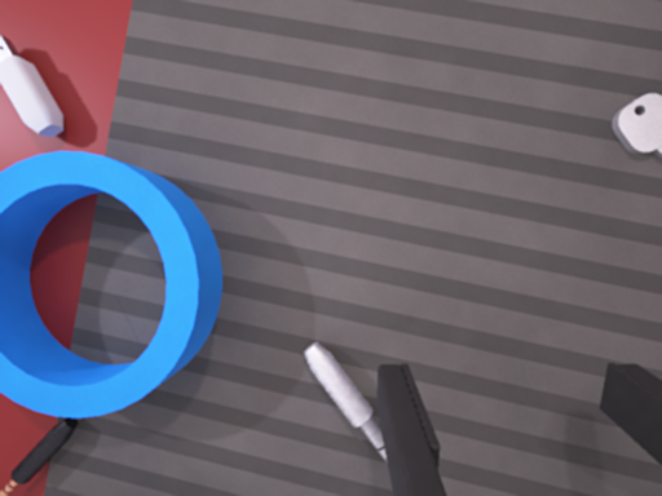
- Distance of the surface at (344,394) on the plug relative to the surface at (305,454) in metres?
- Close to 0.036m.
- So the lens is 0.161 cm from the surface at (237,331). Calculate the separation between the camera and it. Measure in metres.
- It looks closer to 0.161m, so I'd double-check that 0.161 cm.
